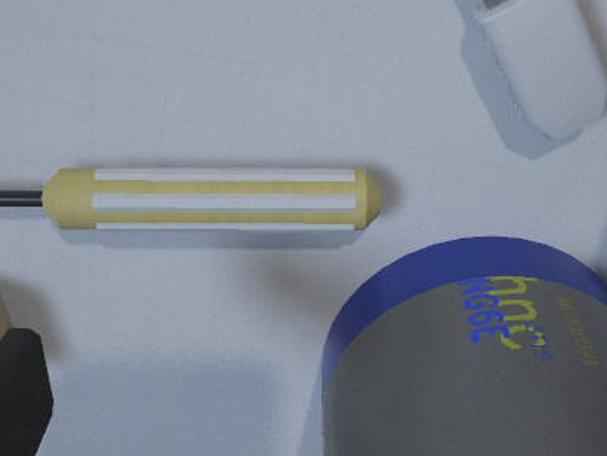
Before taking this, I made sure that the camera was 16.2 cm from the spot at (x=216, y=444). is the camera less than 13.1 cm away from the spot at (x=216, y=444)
No.
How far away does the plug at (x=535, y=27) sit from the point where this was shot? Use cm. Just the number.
11.1
